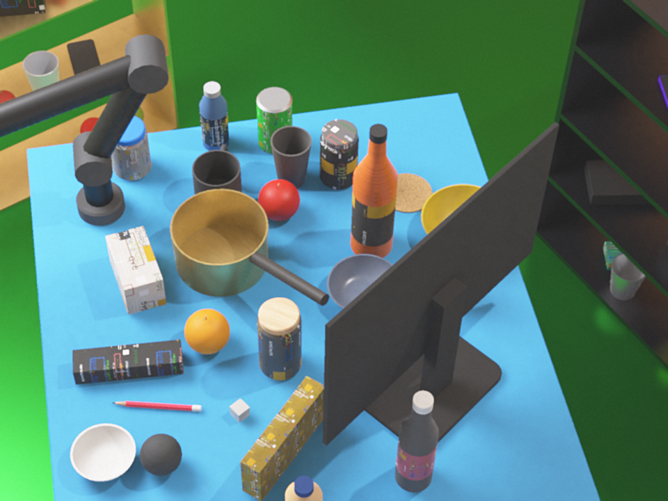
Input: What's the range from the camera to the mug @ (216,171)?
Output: Around 2.53 m.
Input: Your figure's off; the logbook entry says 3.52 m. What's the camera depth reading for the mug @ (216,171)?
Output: 3.52 m.
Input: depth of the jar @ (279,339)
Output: Around 3.03 m.
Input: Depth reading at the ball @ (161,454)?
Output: Around 2.95 m.
